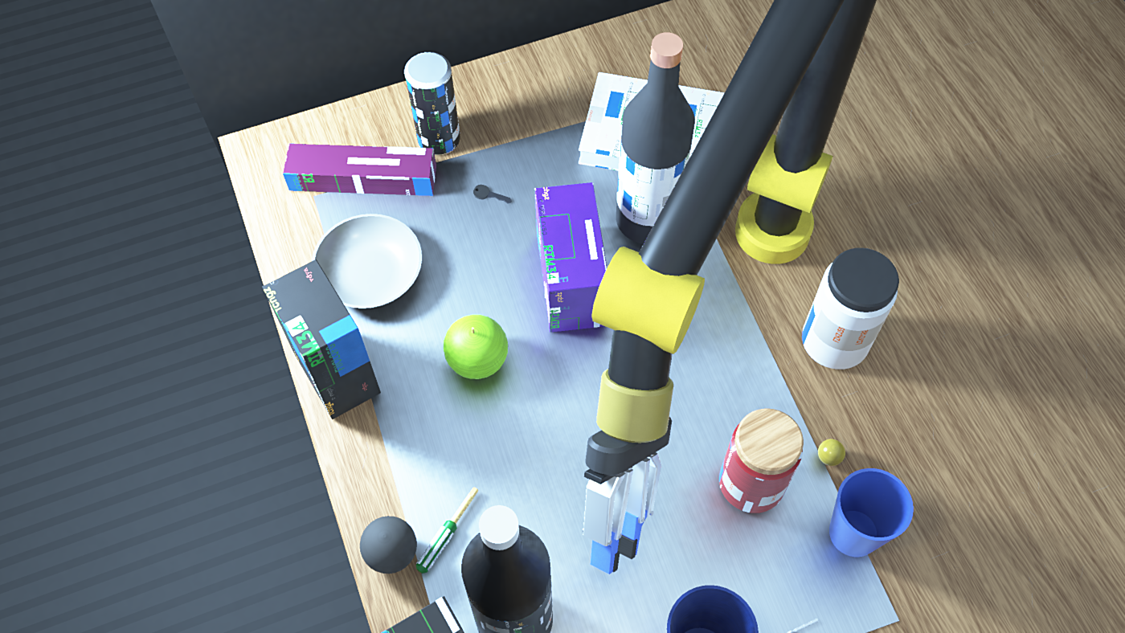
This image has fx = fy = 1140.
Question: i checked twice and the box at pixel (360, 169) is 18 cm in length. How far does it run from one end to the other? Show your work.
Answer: True span ~ 18.0 cm (from the question)
No estimate is needed, so the answer is 18.0 cm.
